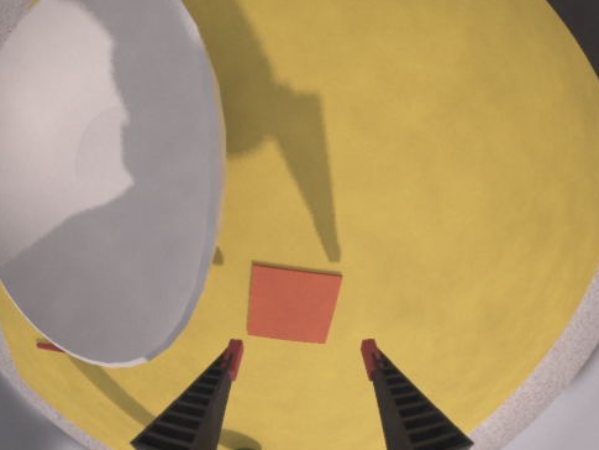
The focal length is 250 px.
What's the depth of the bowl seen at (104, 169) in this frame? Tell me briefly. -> That's 13 centimetres.
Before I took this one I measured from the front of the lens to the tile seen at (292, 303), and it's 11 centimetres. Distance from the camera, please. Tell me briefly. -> It's 11 centimetres away.
